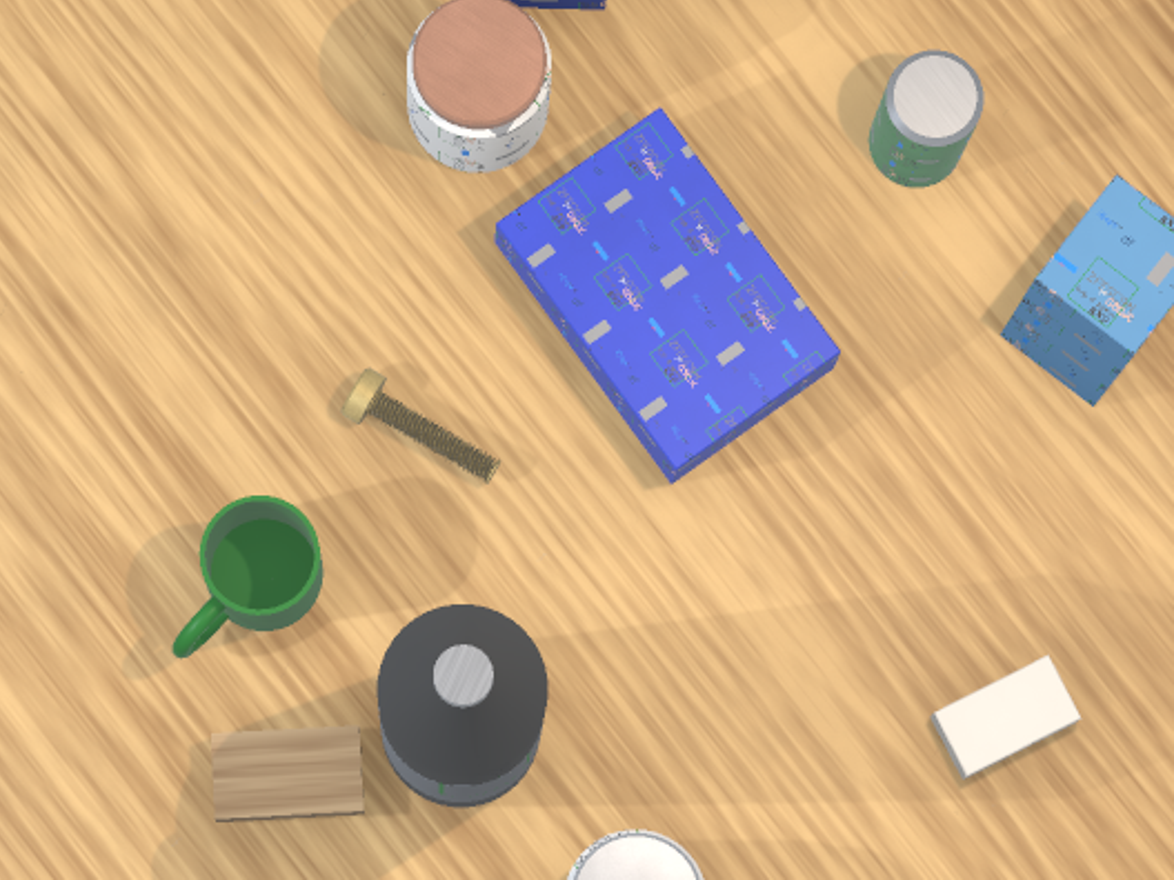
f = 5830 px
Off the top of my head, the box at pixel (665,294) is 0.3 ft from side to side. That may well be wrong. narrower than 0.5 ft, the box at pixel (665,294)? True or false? true
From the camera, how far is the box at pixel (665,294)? 10.5 ft
